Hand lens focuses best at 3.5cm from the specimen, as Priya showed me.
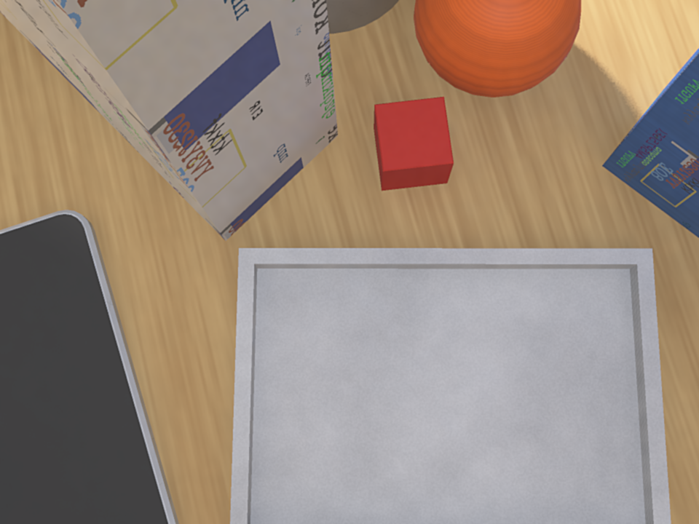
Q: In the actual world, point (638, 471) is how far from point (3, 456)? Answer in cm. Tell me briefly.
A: Between point (638, 471) and point (3, 456), the distance is 22.6cm.
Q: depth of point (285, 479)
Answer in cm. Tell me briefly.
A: The camera is separated from point (285, 479) by 30.7cm.
